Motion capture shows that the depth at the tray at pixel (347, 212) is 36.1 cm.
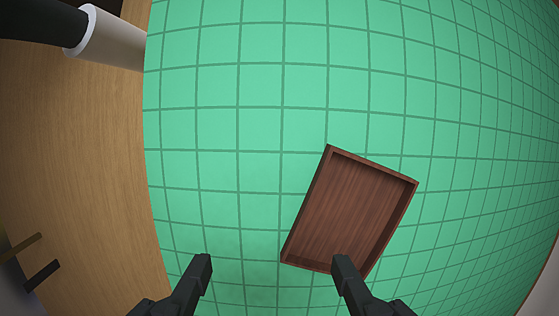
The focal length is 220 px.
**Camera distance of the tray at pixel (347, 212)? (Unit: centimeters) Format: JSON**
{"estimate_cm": 36.1}

